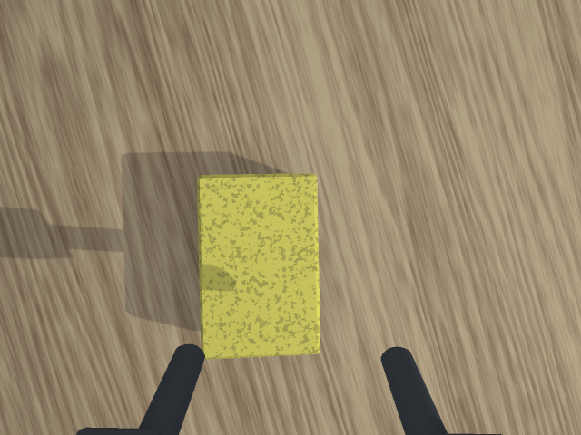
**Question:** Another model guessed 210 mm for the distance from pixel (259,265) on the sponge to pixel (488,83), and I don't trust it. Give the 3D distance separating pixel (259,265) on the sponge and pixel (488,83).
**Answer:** 193 mm

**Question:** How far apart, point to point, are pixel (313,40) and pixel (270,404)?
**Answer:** 240 mm

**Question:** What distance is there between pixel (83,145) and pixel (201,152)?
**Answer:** 73 mm

